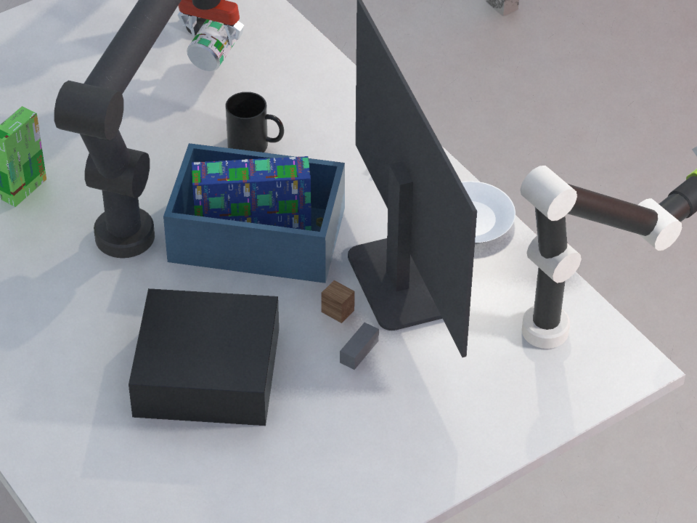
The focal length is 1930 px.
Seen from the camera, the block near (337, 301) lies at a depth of 3.46 m.
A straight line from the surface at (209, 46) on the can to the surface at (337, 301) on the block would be 0.68 m long.
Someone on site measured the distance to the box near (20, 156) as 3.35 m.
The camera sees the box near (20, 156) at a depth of 3.35 m.
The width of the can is 0.07 m.
